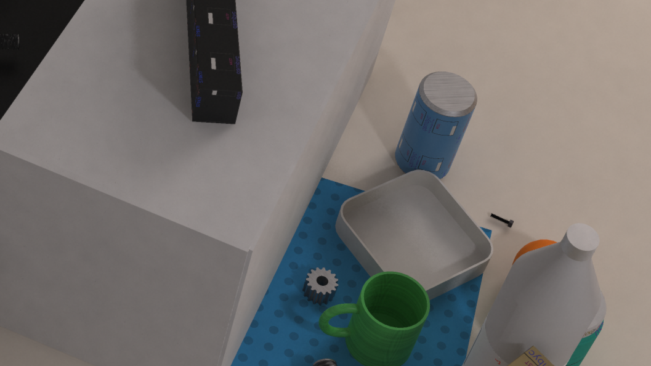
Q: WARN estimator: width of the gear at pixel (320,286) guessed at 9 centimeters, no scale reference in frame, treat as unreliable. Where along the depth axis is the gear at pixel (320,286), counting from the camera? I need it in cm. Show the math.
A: Actual span ≈ 3.4 cm
Endpoints: (304, 281), (335, 291)
Span in pixels = √((335 − 304)² + (291 − 281)²) = 33 px
Focal length ≈ 1540 px
Depth = focal length × actual span / span in pixels = 1540 × 3.4 / 33 = 158.7 cm
